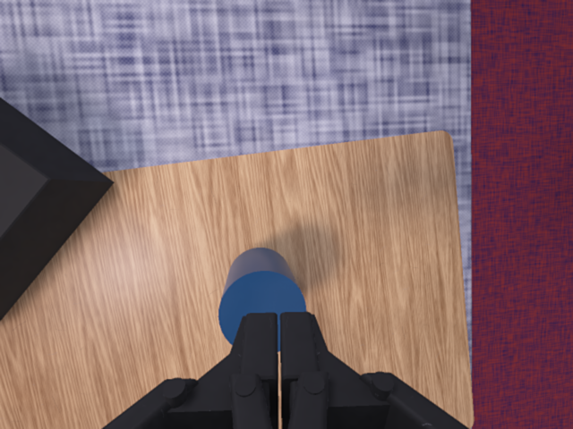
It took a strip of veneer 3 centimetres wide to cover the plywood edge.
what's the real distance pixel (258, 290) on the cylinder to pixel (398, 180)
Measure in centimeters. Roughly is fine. About 16 centimetres
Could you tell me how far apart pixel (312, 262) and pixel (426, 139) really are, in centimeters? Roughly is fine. About 15 centimetres
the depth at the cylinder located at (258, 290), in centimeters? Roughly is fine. About 17 centimetres
